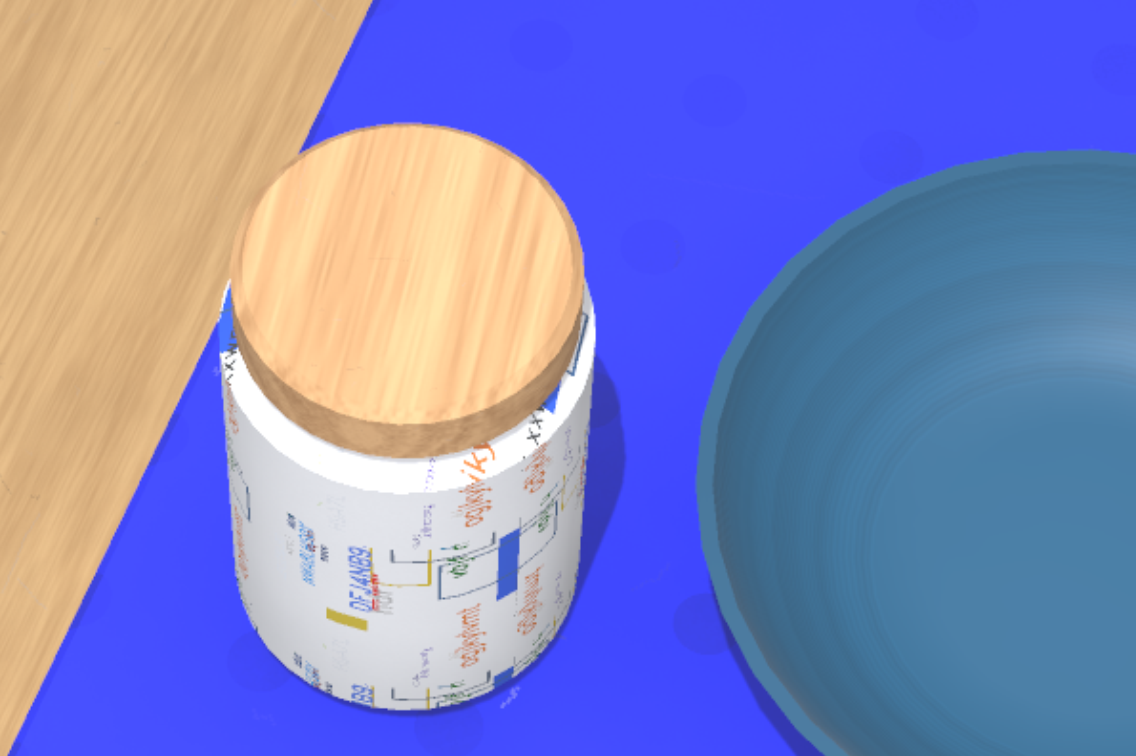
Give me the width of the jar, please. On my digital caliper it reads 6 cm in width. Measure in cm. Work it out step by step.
Real size ≈ 6.0 cm (given)
Answer: 6.0 cm
